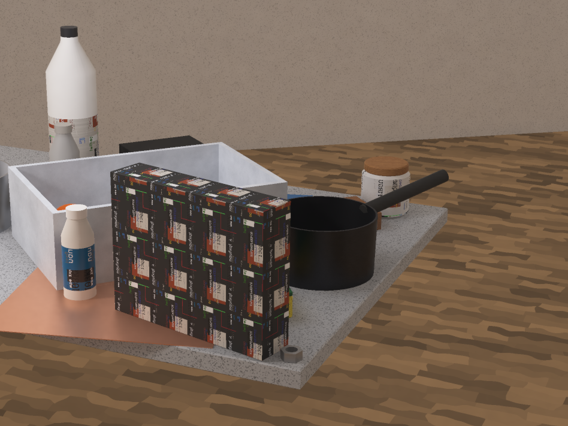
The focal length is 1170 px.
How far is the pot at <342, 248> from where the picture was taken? The camera is 1.74 m from the pot at <342, 248>.
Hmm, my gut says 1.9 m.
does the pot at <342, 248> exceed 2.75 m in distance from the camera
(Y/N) N
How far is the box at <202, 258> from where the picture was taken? Its depth is about 1.54 m.
